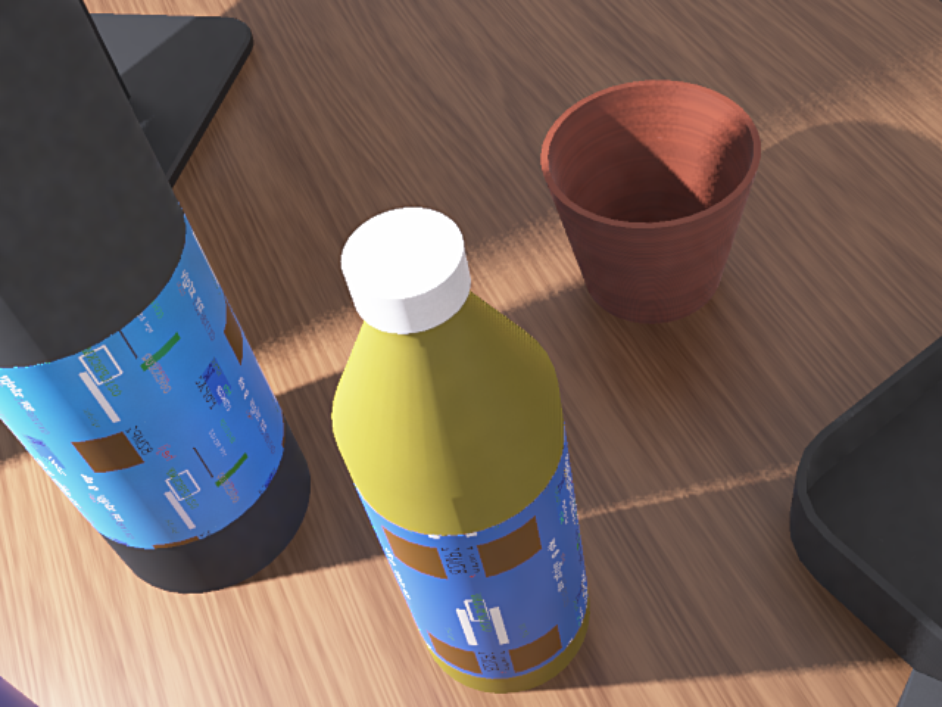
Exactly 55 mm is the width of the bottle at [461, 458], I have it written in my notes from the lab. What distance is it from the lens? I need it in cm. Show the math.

Real span ≈ 5.5 cm (your figure)
Endpoints: (360, 493), (561, 406)
Span in the image = √((561 − 360)² + (493 − 406)²) = 219 px
Focal length ≈ 1080 px
Distance = focal length × real span / span in the image = 1080 × 5.5 / 219 = 27.1 cm
